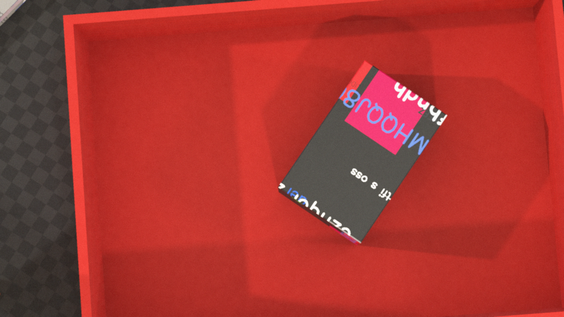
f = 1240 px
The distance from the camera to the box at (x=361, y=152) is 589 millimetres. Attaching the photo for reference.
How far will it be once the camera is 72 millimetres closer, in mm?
517 millimetres.

